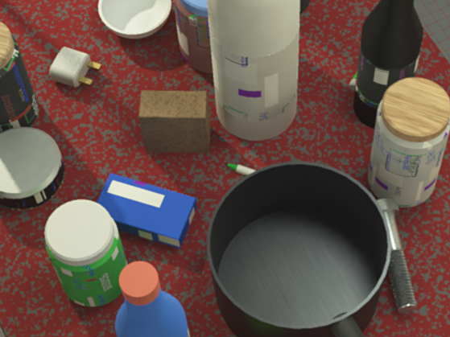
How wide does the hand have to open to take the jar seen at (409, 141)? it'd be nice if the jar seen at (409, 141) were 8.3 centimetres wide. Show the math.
Distance from the camera ~ 103.7 cm
Opposite edges: (374, 133), (444, 151)
Span in pixels = sqrt((444 - 374)**2 + (151 - 133)**2) = 72 px
Focal length ~ 1090 px
Real span = distance from the camera * span in pixels / focal length = 103.7 * 72 / 1090 = 6.8 cm
